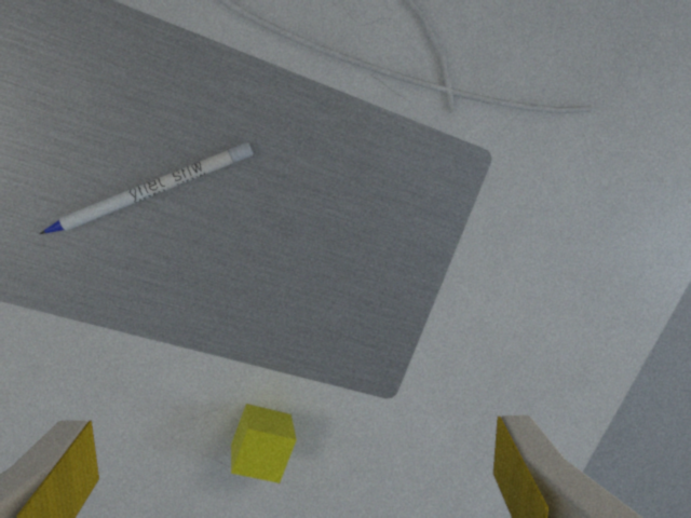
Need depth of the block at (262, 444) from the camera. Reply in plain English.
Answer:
Estimated at 40.7 cm.
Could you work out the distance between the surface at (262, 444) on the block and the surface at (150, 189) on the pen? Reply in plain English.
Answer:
Somewhere around 19.1 cm.
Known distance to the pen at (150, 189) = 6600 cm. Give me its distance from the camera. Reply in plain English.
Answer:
I think there's been a mix-up: it looks like 37.5 cm, not 6600 cm.
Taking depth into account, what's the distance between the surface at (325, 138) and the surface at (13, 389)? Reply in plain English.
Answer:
approx 27.7 cm
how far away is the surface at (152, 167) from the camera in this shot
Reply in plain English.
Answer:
Approximately 38.1 cm.
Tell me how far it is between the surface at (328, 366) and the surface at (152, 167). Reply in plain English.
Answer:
Approximately 19.2 cm.
